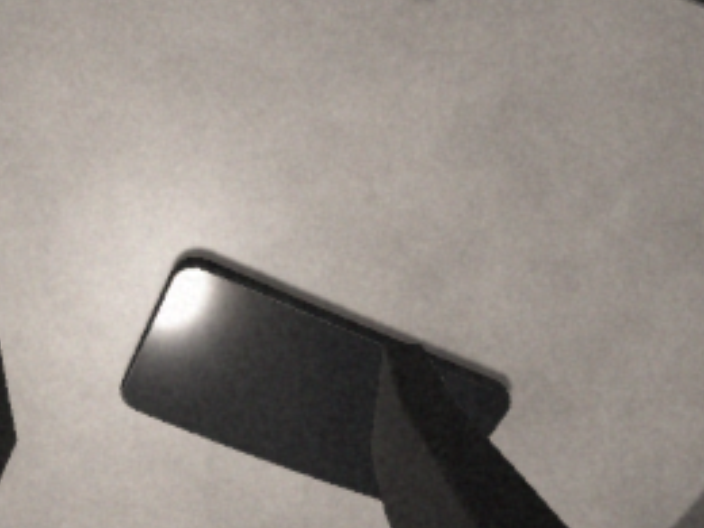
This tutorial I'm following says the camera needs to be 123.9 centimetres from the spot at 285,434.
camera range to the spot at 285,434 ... 29.2 centimetres
